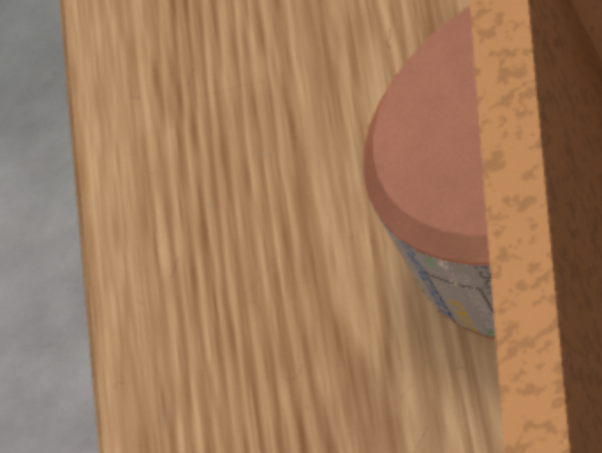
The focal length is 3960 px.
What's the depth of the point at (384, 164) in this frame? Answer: about 33.5 in
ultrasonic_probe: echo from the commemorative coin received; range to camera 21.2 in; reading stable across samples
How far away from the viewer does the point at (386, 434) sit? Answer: about 33.4 in
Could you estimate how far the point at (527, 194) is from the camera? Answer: about 24.7 in
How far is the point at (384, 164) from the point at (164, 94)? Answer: about 4.5 in
